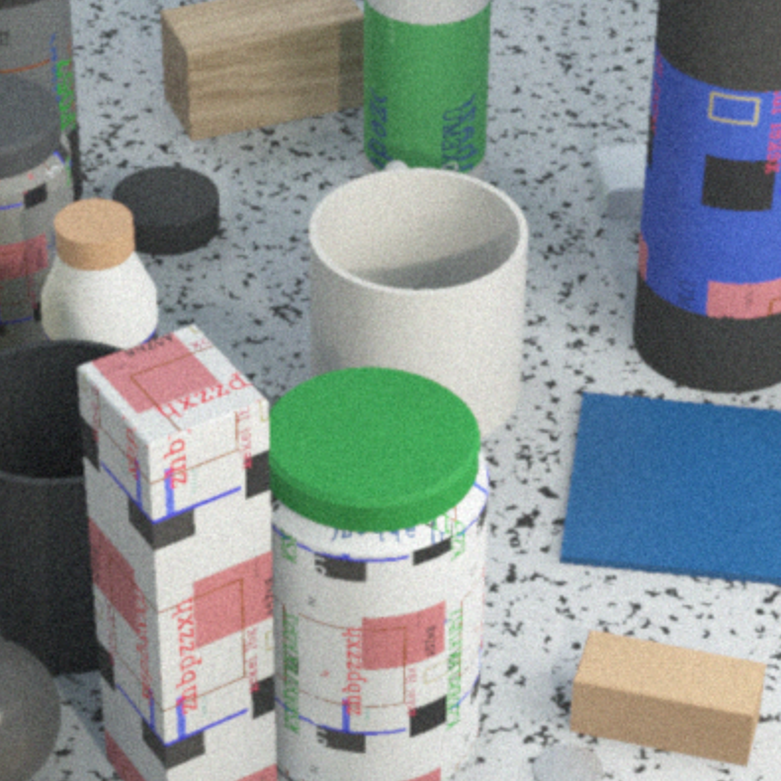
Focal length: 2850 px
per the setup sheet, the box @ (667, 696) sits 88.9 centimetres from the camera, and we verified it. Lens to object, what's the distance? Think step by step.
Depth ≈ 88.9 cm (as stated)
So the depth is 88.9 cm.
